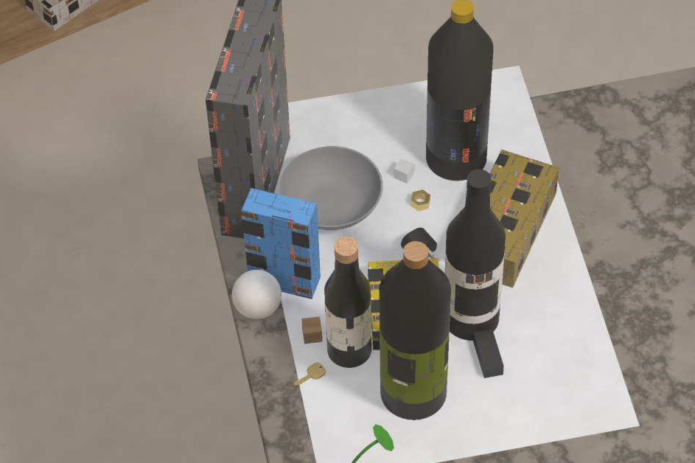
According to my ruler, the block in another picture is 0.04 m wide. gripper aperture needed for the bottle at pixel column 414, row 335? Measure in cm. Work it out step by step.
Depth ≈ 242.2 cm
Opposite edges: (379, 330), (449, 330)
Size in pixels = 449 - 379 = 70 px
Focal length ≈ 1950 px
True size = depth * size in pixels / focal length = 242.2 * 70 / 1950 = 8.7 cm
